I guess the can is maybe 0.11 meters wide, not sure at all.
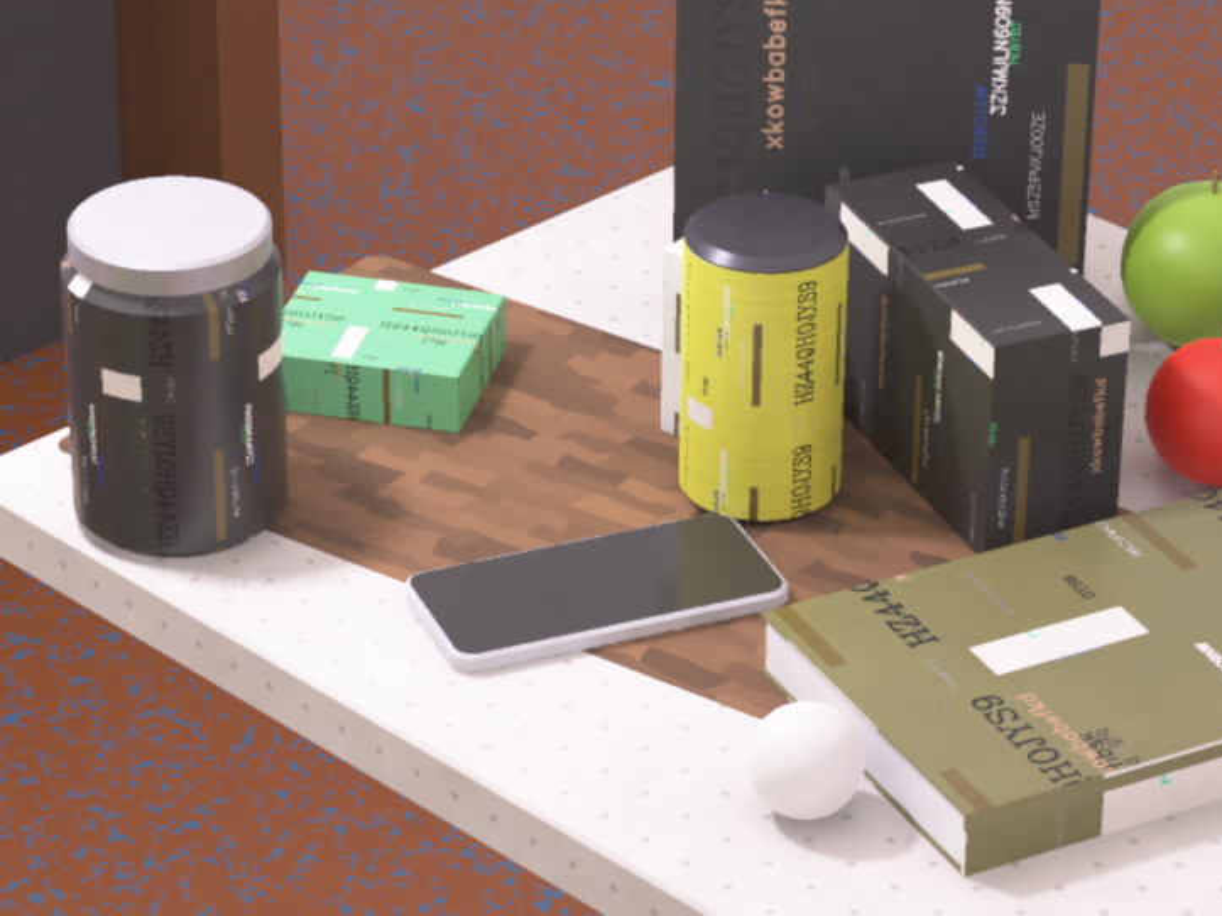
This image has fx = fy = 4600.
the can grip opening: 0.07 meters.
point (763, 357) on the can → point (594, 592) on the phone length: 0.12 meters.
